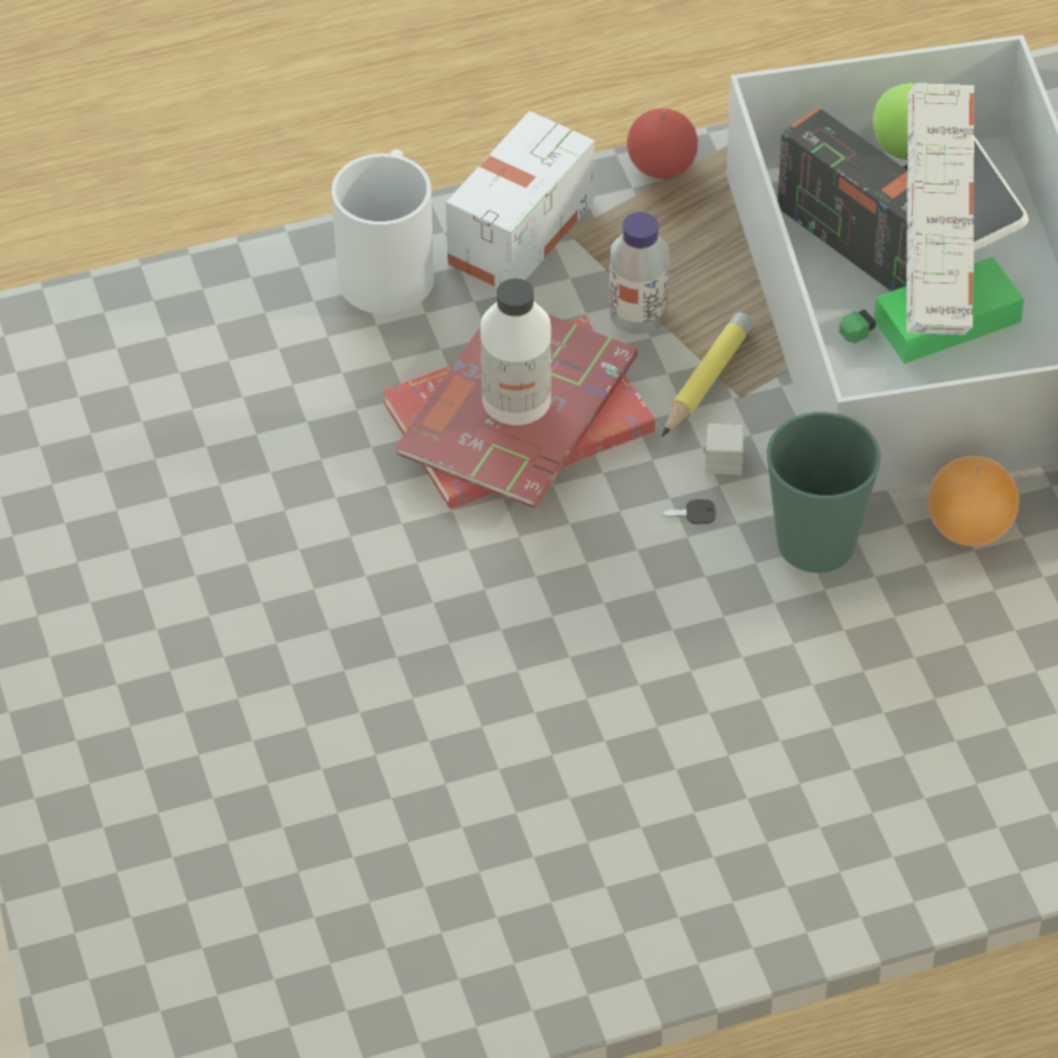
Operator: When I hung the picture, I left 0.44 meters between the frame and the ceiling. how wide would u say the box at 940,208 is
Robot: 0.05 meters
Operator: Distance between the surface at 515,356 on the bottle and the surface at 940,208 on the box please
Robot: 0.37 meters
